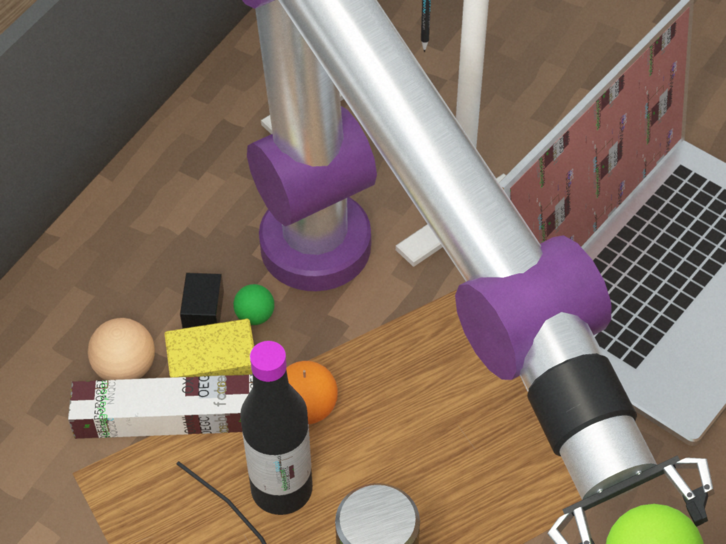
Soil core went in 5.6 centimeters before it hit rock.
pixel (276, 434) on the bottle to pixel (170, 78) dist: 67 centimeters
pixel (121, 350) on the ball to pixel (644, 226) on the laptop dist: 58 centimeters
